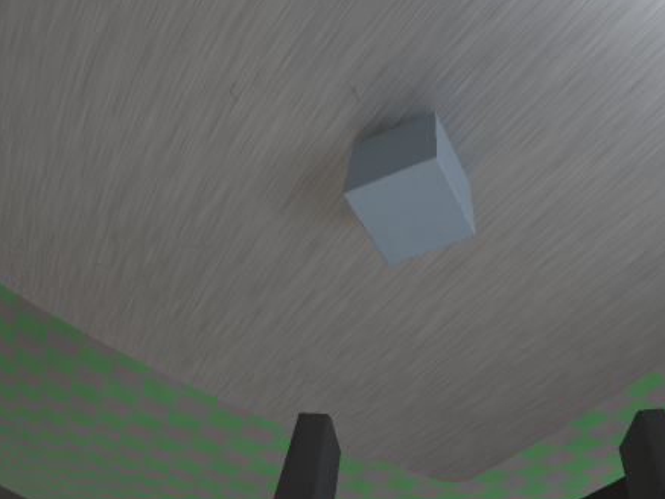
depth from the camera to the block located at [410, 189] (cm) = 17.2
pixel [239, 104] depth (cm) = 19.9
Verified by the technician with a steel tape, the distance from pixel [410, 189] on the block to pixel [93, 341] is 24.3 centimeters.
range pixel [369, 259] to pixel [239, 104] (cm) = 9.1
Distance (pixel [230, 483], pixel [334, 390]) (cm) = 18.7
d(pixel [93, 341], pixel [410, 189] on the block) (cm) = 24.3
